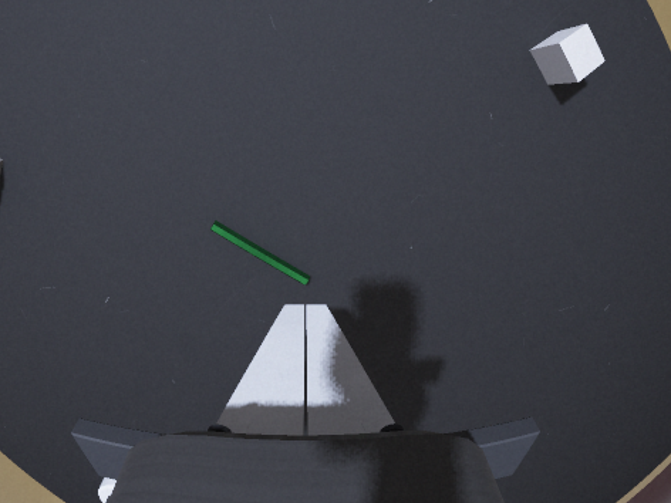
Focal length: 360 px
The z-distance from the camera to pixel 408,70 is 19.4 centimeters.
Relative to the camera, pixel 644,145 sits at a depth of 22.4 centimeters.
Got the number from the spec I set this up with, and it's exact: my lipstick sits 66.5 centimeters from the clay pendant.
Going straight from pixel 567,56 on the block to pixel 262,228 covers 21.8 centimeters.
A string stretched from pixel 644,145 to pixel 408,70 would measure 22.6 centimeters.
